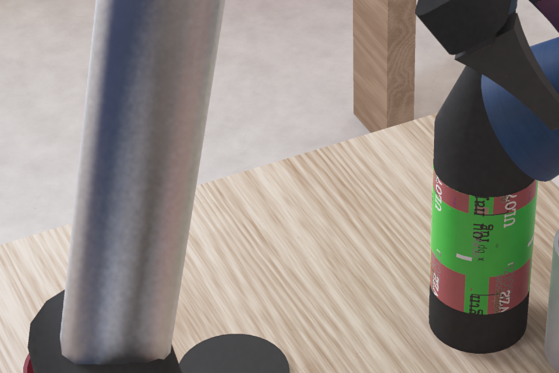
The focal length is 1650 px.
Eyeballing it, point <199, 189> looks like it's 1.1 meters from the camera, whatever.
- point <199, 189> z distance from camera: 1.43 meters
